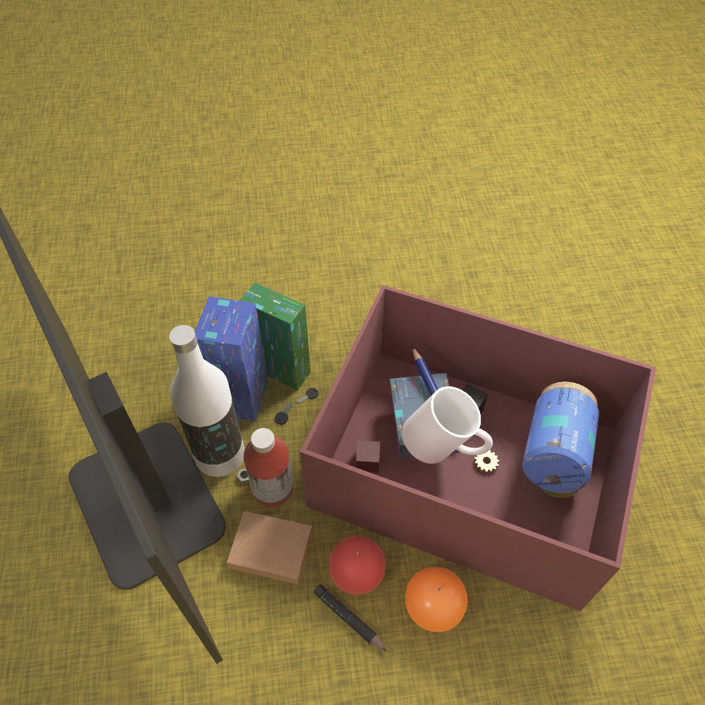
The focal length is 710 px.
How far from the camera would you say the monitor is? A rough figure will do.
41 inches

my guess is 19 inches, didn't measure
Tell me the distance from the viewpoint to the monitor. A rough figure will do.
41 inches

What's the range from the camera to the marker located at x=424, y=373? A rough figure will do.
41 inches

